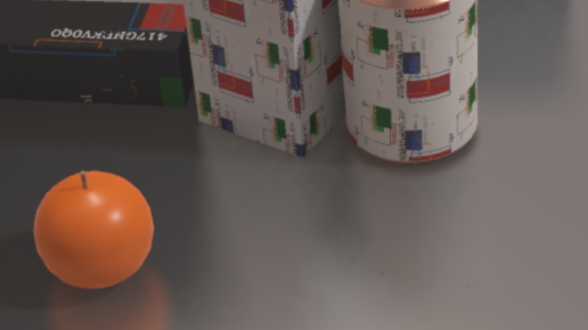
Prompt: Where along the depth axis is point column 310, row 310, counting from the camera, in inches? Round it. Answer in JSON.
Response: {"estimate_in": 31}

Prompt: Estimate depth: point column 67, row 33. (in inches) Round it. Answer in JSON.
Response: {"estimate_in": 36}

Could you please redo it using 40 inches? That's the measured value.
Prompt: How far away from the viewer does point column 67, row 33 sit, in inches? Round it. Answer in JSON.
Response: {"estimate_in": 40}

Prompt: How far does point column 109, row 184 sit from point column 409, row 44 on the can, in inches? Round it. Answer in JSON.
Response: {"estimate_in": 7}

